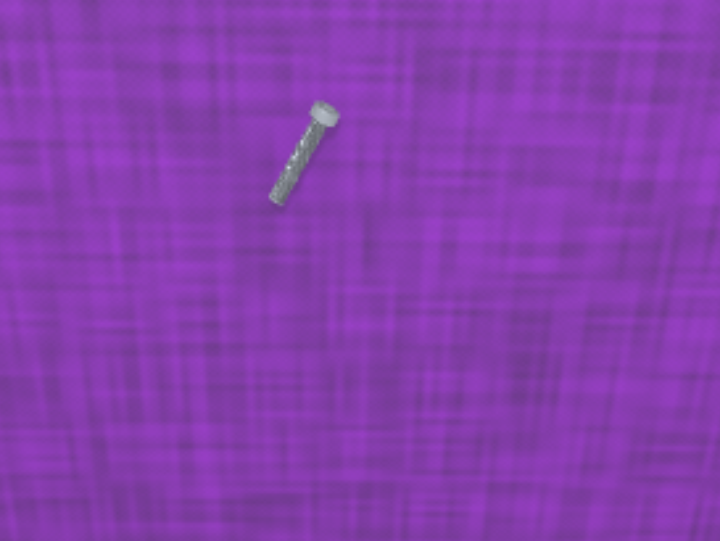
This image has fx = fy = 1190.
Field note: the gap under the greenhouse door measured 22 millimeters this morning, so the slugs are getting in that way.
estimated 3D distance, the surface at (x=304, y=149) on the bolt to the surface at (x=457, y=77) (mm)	28
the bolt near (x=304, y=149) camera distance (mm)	198
